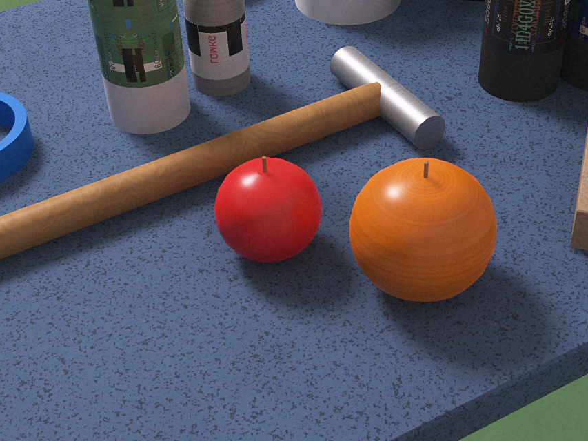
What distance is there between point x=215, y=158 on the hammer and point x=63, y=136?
13.3 centimeters
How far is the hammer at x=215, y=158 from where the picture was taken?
65.2 centimeters
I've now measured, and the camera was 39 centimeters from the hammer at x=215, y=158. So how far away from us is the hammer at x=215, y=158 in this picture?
39 centimeters
